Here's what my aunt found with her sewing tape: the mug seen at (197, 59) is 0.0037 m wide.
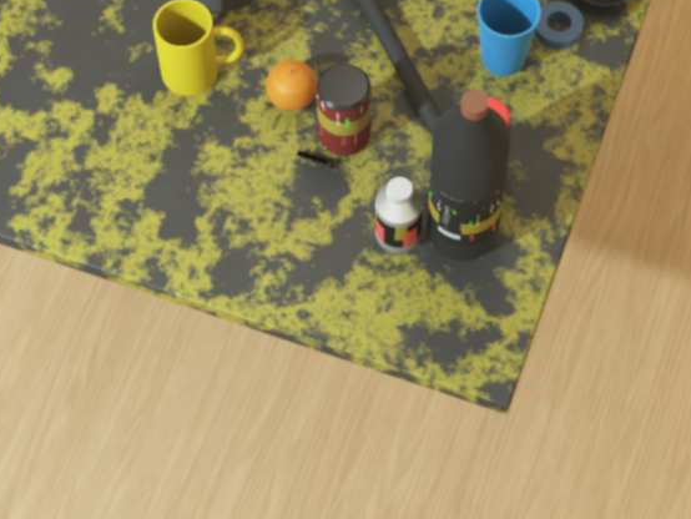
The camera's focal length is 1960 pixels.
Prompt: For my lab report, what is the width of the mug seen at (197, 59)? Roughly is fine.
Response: It looks closer to 0.1 m, so I'd double-check that 0.0037 m.

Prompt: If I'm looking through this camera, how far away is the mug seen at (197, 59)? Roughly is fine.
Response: approximately 2.4 m

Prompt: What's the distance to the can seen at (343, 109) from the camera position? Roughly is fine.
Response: approximately 2.4 m

